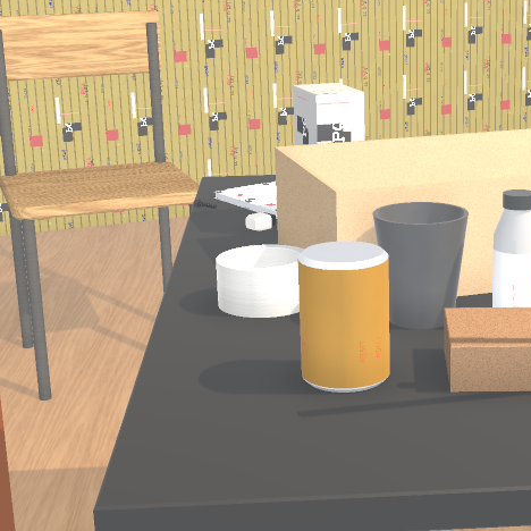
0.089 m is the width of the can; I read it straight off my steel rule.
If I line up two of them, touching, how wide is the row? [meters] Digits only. 0.178
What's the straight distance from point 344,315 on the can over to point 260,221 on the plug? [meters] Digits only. 0.678
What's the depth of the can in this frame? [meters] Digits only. 1.125
